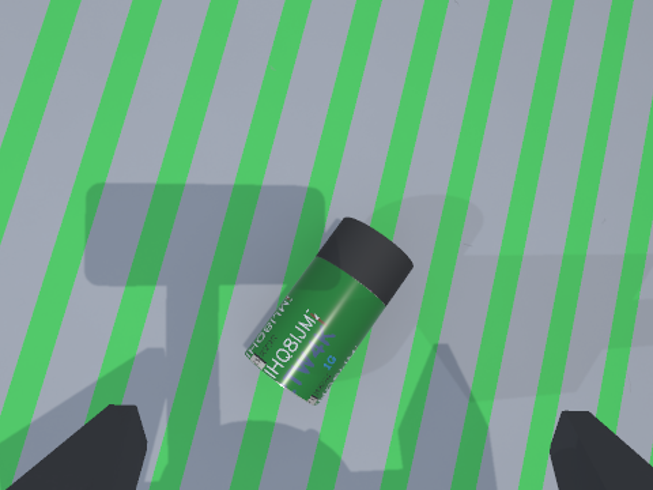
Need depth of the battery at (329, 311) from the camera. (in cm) 15.3
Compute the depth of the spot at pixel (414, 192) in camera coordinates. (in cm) 18.6
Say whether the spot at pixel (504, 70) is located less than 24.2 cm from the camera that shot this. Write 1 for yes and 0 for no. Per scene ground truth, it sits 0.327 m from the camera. 0
